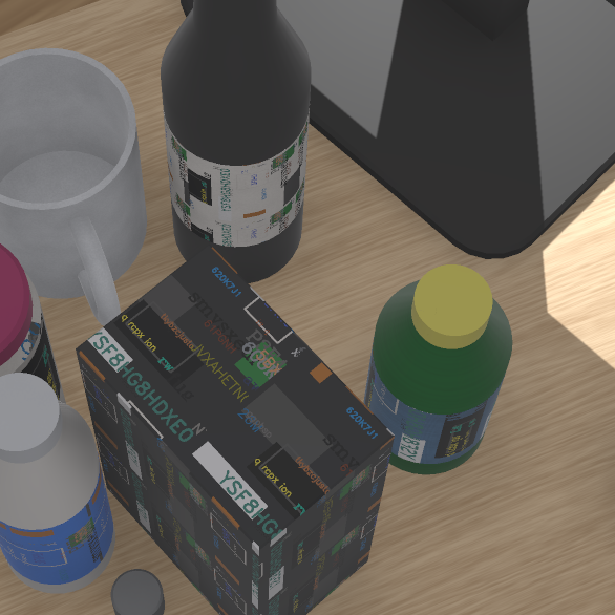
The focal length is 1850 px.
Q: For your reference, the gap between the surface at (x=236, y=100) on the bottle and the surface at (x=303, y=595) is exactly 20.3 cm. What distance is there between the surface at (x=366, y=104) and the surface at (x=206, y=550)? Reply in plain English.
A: The direct distance between the surface at (x=366, y=104) and the surface at (x=206, y=550) works out to 26.1 cm.
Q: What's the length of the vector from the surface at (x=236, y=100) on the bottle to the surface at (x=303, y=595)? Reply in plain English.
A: As the crow flies, the surface at (x=236, y=100) on the bottle to the surface at (x=303, y=595) is 20.3 cm.
